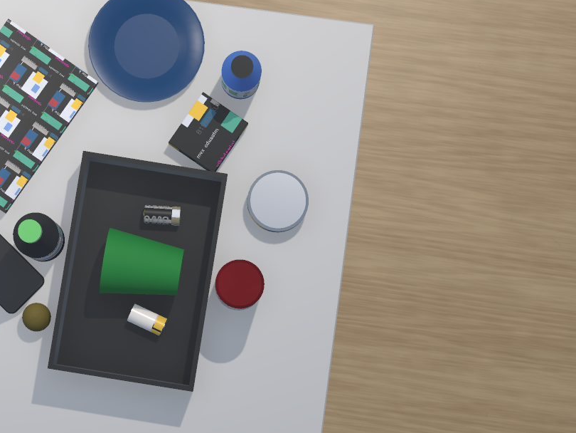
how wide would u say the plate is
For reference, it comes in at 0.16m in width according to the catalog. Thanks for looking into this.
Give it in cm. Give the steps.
Real span = 16.0 cm (given)
No estimate is needed, so the answer is 16.0 cm.
